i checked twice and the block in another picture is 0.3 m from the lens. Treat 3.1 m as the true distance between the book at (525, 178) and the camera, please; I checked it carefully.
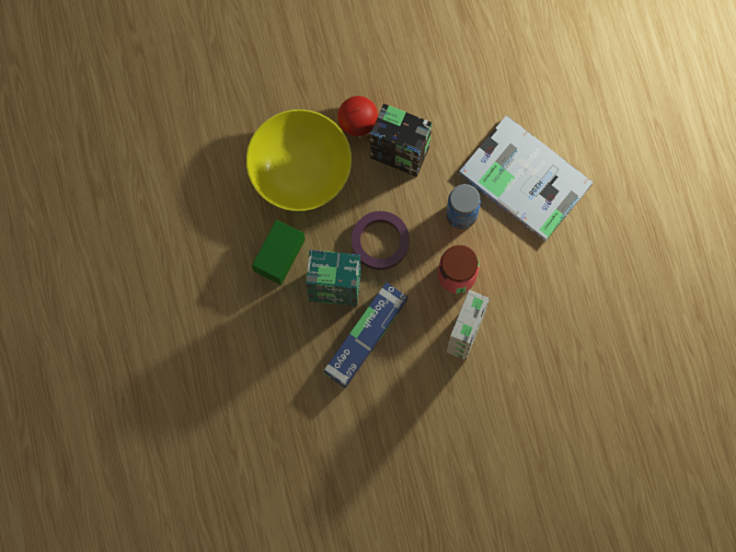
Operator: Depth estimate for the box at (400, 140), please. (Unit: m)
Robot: 2.98
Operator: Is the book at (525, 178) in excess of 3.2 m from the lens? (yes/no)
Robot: No.
